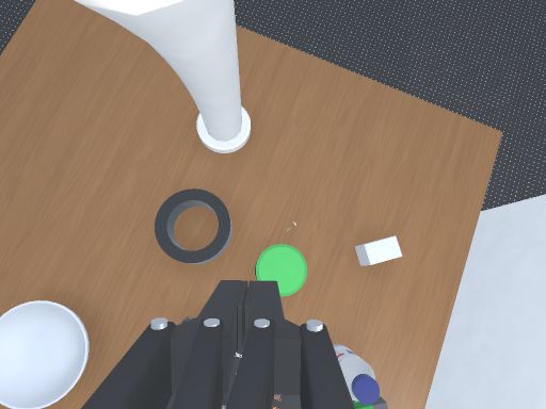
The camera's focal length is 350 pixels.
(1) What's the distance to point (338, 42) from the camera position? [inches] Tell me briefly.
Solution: 65.2 in, roughly.
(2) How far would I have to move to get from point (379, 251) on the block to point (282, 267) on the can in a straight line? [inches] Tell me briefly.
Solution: I'd say 6.7 in.
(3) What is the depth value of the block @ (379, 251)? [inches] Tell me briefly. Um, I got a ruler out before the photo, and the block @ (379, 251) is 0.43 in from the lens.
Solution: It looks closer to 20.7 in, so I'd double-check that 0.43 in.
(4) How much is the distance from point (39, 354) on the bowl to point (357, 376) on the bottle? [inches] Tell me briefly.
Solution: 17.9 in
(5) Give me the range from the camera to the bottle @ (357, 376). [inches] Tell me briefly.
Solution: The bottle @ (357, 376) sits about 16.5 in away.
